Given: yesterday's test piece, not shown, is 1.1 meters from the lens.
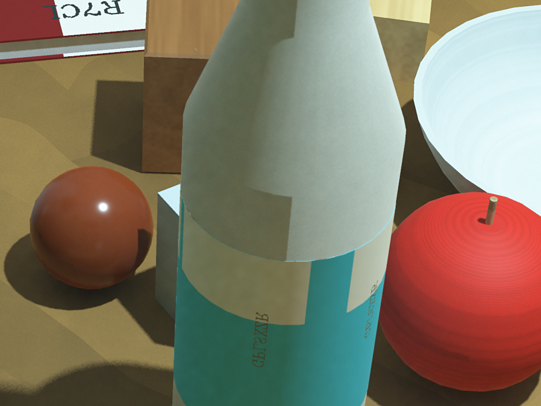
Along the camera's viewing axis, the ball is 0.558 meters out.
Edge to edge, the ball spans 0.042 meters.
